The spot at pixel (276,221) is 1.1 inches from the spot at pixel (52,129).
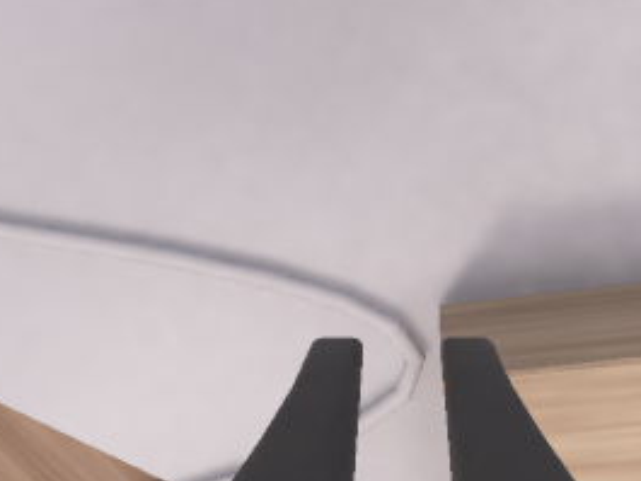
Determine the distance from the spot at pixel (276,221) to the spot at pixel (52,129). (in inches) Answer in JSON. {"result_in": 1.1}
